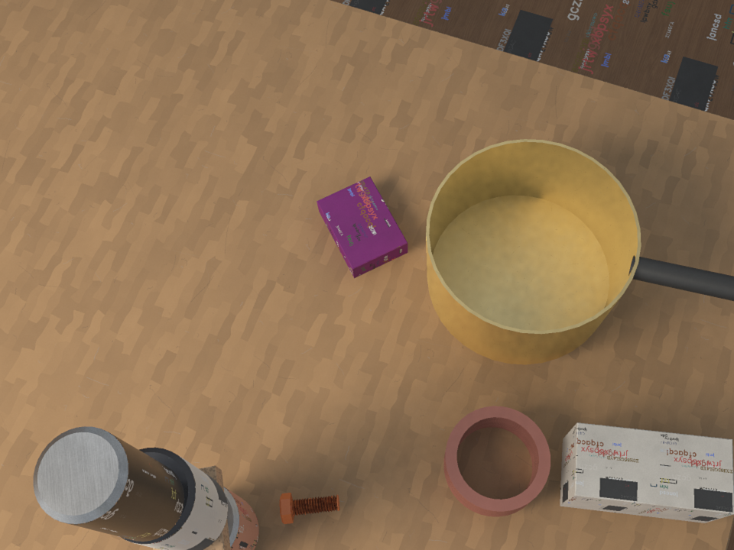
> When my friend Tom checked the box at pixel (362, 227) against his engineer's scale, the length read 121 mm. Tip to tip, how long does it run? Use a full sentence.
The true length of the box at pixel (362, 227), not its pixel size, is 121 mm.
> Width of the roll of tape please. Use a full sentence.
For the roll of tape, the width is 131 mm.
